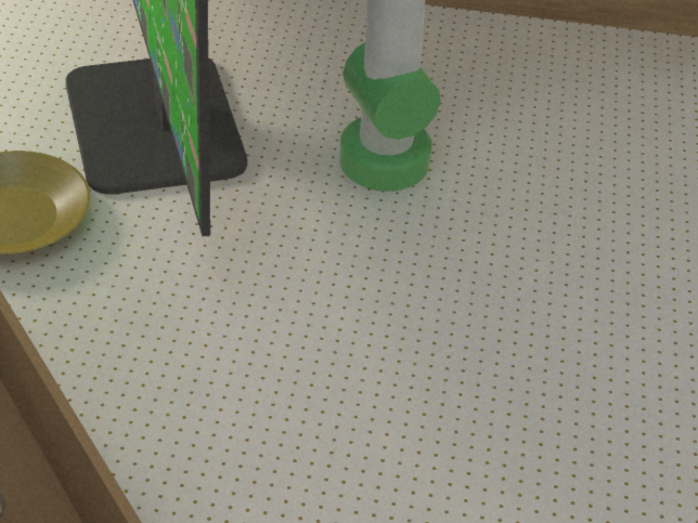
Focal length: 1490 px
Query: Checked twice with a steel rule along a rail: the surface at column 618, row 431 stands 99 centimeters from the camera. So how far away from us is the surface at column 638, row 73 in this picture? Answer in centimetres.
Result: 129
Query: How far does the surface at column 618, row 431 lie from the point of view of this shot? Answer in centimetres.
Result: 99
